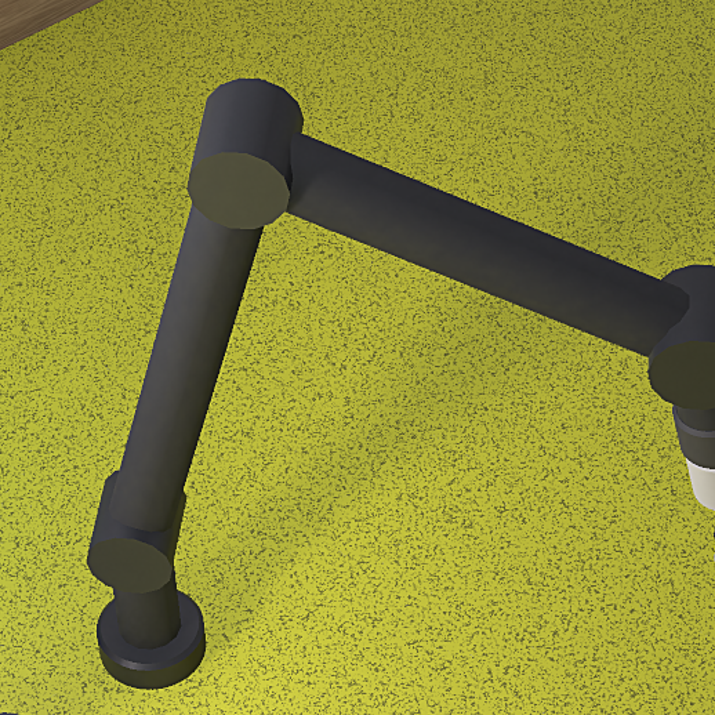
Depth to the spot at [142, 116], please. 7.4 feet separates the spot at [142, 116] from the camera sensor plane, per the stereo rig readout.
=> 7.4 feet
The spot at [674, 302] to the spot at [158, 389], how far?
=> About 1.1 feet
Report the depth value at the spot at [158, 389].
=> About 5.3 feet
